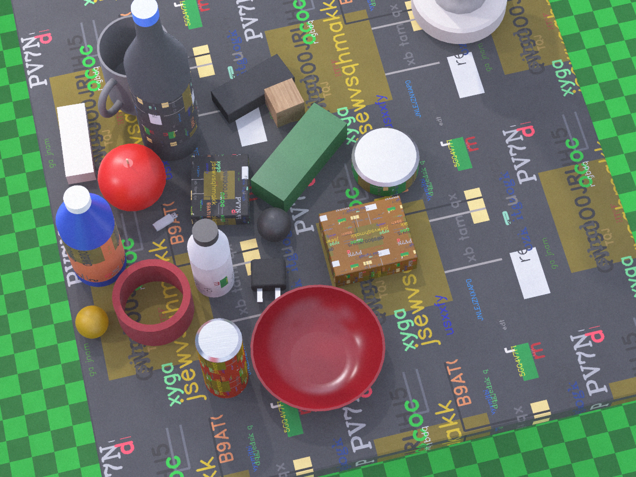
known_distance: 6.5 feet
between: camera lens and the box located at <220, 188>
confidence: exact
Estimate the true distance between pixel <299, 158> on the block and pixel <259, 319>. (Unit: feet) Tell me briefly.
Straight line: 0.7 feet.
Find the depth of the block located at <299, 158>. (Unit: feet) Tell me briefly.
Depth: 6.5 feet.
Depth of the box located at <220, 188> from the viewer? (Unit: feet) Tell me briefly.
6.5 feet, going by the figure you gave.
